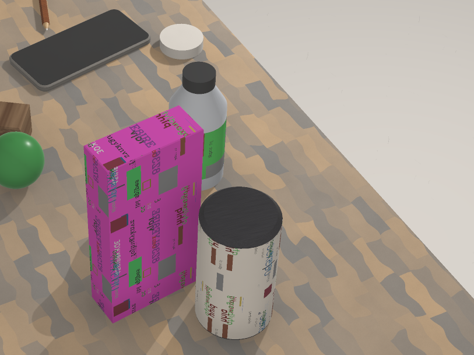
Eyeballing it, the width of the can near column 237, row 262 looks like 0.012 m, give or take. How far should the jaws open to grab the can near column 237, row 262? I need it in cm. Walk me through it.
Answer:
Depth ≈ 90.4 cm
Endpoints: (196, 261), (276, 264)
Apparent size = √((276 − 196)² + (264 − 261)²) = 80 px
Focal length ≈ 1140 px
Actual size = depth × apparent size / focal length = 90.4 × 80 / 1140 = 6.3 cm
